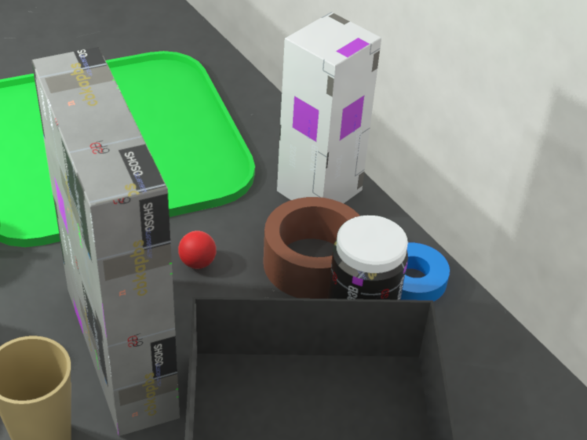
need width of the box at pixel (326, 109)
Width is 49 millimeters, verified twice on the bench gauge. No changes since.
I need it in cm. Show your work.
True span = 4.9 cm (your figure)
So the width is 4.9 cm.
